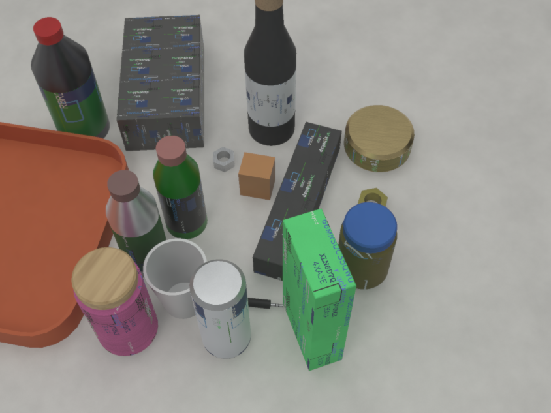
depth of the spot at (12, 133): 924 millimeters
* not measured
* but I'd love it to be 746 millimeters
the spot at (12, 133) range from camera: 924 millimeters
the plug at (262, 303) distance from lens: 808 millimeters
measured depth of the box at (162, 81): 907 millimeters
